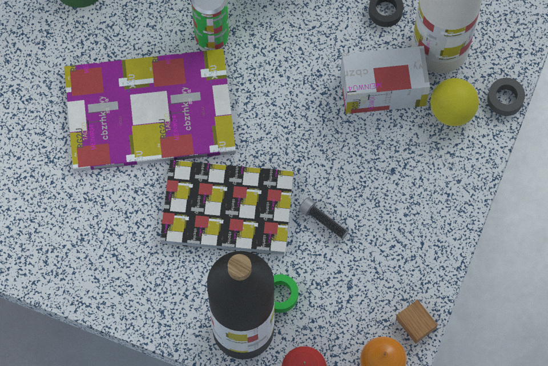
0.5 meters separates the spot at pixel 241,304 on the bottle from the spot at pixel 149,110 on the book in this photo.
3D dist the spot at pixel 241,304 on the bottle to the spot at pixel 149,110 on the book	0.5 meters
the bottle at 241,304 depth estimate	2.4 meters
